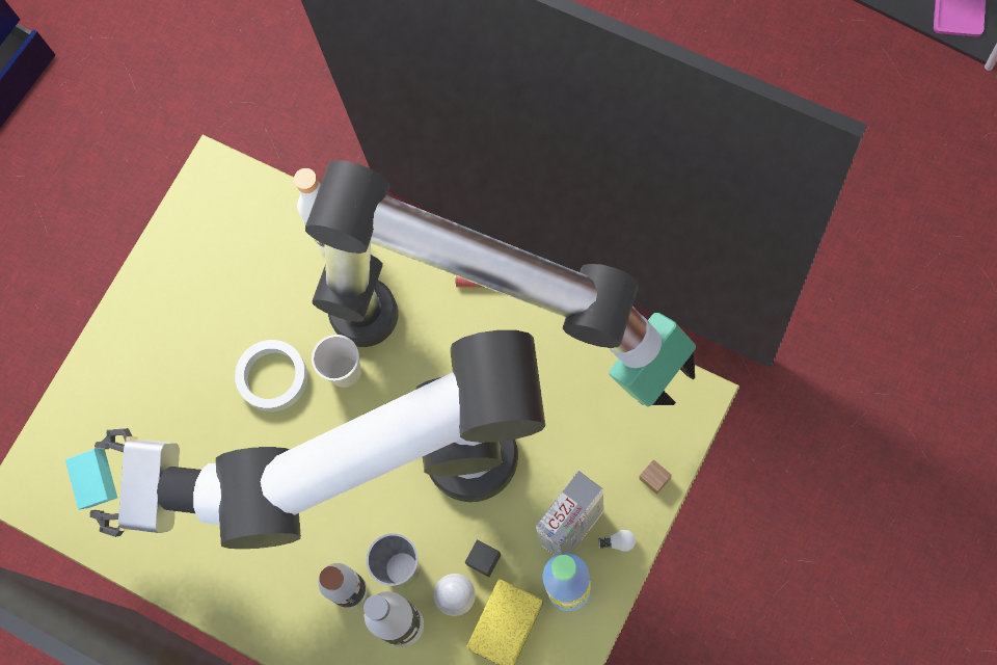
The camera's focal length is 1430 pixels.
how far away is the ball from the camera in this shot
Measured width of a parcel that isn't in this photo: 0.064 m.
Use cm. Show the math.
Real span ≈ 5.5 cm
Edge pixels: (434, 594), (475, 594)
Span in pixels = 475 − 434 = 41 px
Depth = focal length × real span ÷ span in pixels = 1430 × 5.5 ÷ 41 = 191.8 cm
